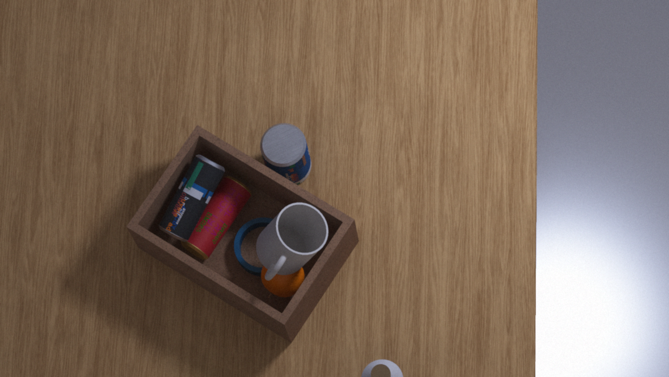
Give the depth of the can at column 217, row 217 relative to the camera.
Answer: 3.27 meters
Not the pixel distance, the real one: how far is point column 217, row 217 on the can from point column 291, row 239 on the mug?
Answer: 0.14 meters
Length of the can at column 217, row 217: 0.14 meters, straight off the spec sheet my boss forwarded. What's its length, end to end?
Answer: 0.14 meters
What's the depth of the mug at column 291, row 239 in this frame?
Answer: 3.22 meters
